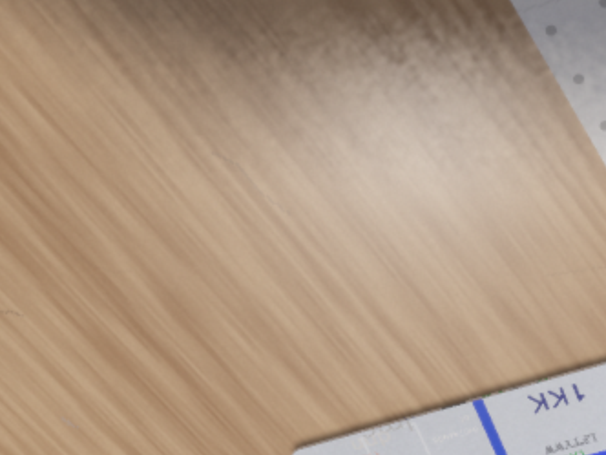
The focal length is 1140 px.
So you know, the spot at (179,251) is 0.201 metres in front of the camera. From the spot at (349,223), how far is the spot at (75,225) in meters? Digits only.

0.047

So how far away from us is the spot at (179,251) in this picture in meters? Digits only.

0.201

